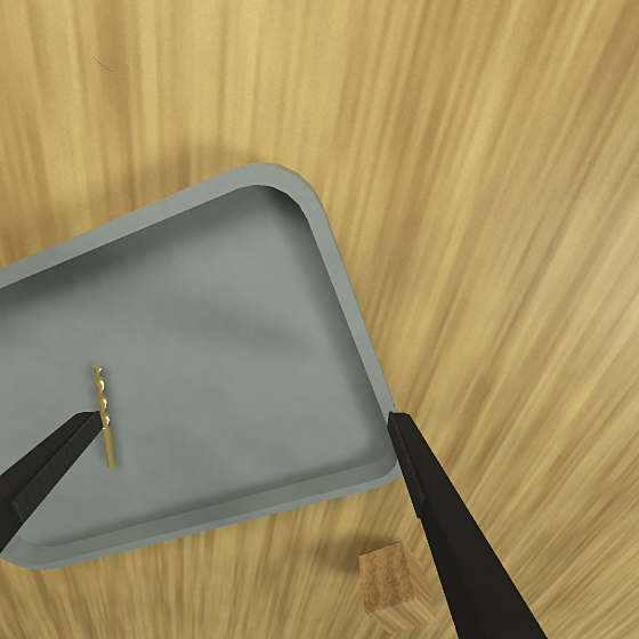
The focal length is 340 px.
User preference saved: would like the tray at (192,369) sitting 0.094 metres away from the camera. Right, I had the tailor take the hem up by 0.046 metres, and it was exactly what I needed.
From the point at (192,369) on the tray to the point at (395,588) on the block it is 0.165 metres.
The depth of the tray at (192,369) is 0.144 metres.
